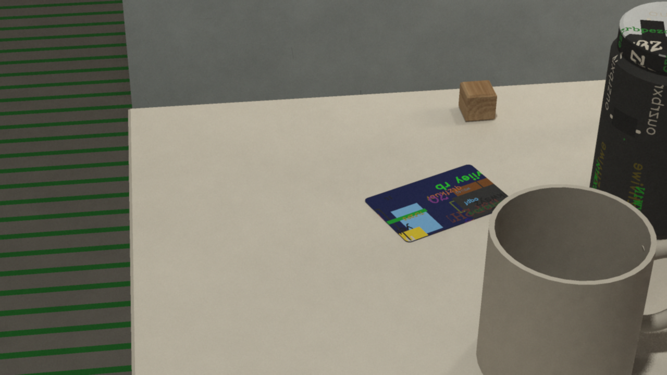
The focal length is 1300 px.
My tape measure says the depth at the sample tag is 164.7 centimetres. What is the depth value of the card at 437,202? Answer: about 85.7 centimetres
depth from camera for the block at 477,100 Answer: about 93.1 centimetres
